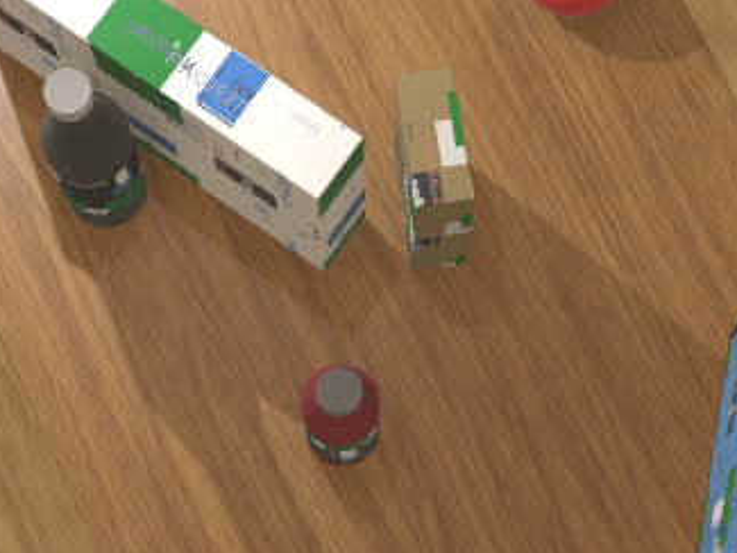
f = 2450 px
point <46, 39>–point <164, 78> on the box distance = 0.12 m.
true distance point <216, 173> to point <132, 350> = 0.15 m.
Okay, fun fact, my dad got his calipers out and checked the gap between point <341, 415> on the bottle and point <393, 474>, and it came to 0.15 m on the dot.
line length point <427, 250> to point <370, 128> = 0.13 m.
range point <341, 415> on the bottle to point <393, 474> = 0.15 m.
